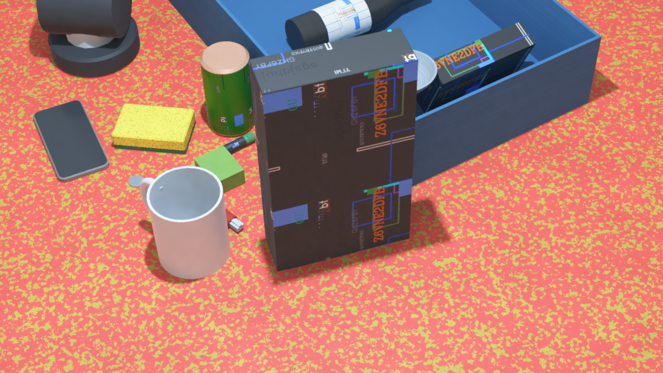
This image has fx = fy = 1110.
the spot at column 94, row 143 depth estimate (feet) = 5
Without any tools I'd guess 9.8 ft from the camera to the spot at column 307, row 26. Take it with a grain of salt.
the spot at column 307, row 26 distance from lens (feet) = 5.3
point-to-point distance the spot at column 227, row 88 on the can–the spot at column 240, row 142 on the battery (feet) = 0.3
